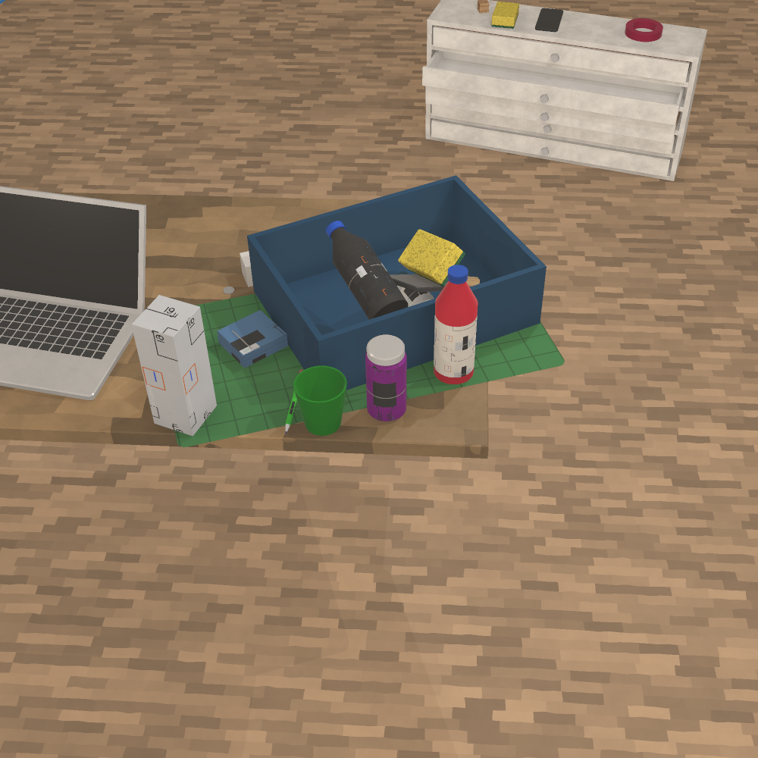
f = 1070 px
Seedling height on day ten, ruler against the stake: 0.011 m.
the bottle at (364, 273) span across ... 0.06 m
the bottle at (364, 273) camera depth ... 1.66 m
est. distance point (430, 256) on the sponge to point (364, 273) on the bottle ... 0.15 m
